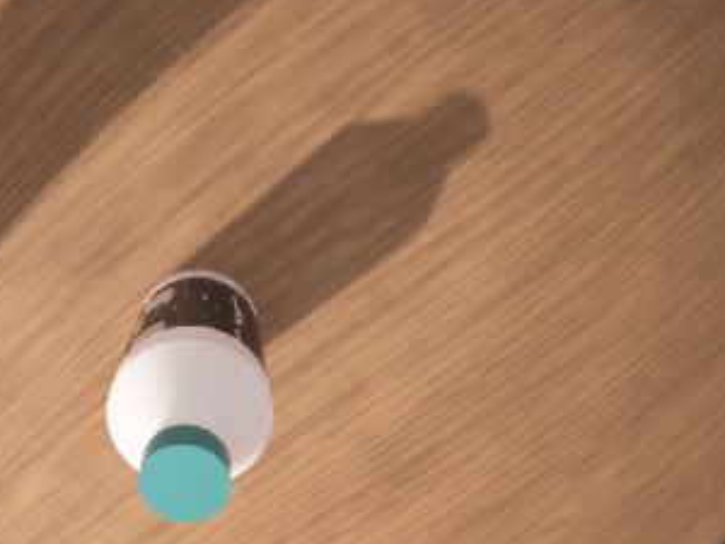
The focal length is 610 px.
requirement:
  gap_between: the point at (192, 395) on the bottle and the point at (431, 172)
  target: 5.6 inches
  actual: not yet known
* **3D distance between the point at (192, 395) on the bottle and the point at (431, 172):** 7.3 inches.
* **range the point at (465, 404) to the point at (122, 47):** 11 inches.
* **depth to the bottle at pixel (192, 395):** 7.7 inches.
